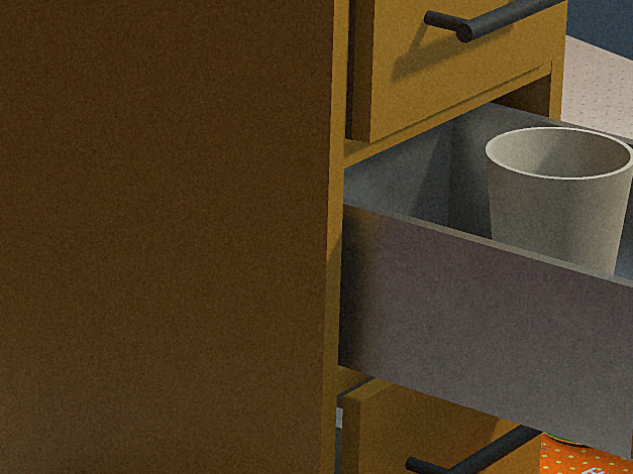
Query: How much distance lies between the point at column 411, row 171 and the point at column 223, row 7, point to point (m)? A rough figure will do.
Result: 0.2 metres
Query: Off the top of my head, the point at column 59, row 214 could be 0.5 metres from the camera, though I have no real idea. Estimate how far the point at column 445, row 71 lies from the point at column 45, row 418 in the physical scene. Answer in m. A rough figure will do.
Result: 0.3 metres
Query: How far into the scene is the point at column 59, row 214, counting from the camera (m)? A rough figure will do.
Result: 1.8 metres
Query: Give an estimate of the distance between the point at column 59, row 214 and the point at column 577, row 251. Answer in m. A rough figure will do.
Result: 0.3 metres
